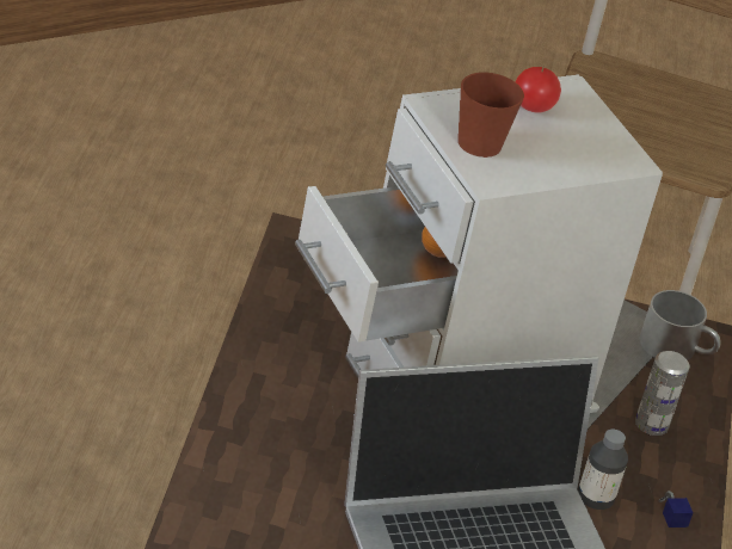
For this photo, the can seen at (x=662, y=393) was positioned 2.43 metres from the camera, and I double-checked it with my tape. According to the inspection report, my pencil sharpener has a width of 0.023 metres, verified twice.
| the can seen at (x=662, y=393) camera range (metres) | 2.43 |
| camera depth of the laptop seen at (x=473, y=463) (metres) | 2.31 |
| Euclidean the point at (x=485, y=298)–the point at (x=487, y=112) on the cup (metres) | 0.2 |
